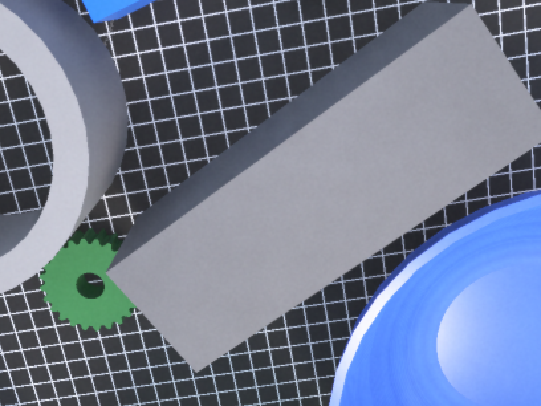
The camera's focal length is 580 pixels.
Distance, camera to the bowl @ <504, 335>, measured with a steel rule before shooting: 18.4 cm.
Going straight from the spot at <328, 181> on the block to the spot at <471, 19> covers 4.5 cm.
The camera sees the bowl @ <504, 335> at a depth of 18.4 cm.
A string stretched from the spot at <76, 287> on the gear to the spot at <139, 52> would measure 7.1 cm.
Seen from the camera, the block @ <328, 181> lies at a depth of 13.1 cm.
